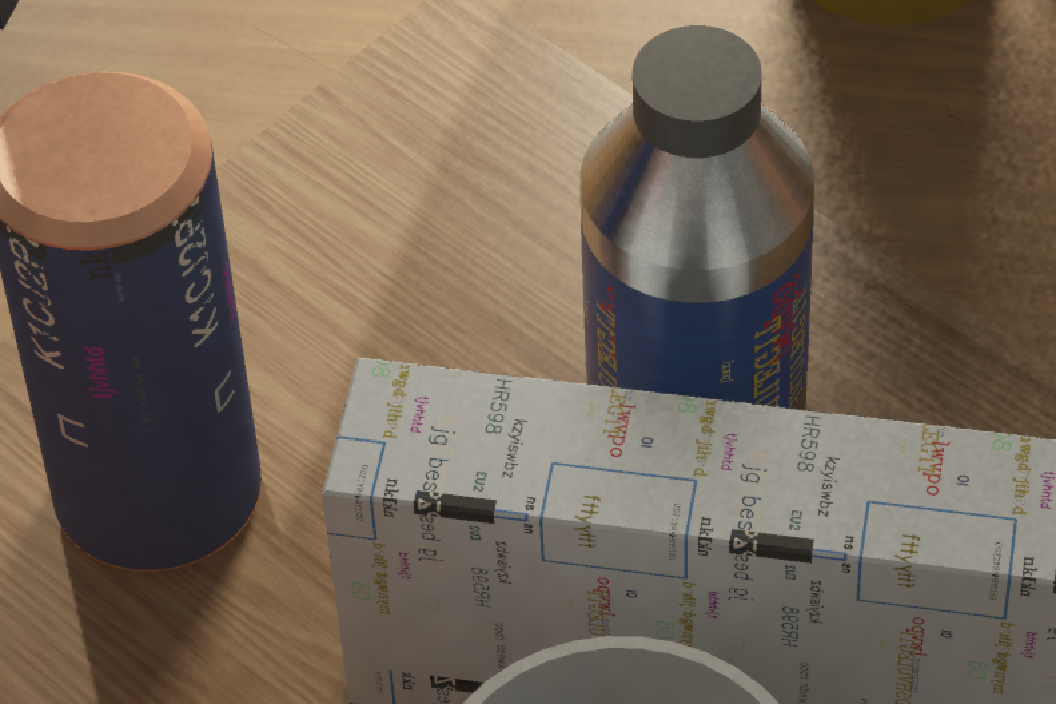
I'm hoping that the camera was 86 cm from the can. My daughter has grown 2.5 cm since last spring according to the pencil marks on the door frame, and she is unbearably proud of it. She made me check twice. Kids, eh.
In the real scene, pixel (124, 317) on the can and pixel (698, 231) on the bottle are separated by 13.5 cm, point to point.
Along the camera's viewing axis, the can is 82.4 cm out.
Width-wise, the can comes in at 5.2 cm.
